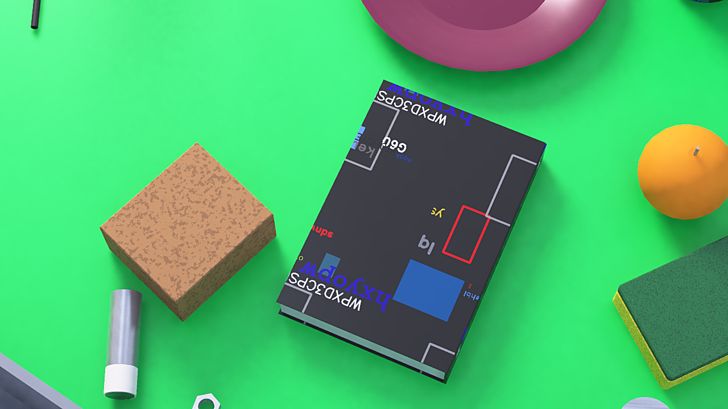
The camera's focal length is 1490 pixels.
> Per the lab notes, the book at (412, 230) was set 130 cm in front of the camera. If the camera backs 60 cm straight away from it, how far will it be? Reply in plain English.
It works out to 190 cm.
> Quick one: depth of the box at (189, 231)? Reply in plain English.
It's 127.7 cm away.
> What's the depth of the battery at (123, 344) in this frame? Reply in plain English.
It's 126.9 cm away.
